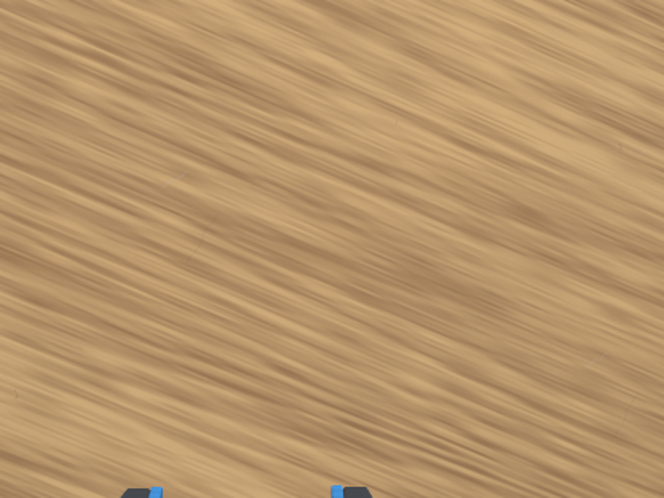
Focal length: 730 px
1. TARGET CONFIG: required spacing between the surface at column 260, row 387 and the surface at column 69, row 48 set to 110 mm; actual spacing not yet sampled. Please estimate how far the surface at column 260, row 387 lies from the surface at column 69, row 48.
It's about 149 mm.
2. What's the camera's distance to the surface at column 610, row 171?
It's about 298 mm away.
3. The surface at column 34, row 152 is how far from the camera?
Looks like 268 mm.
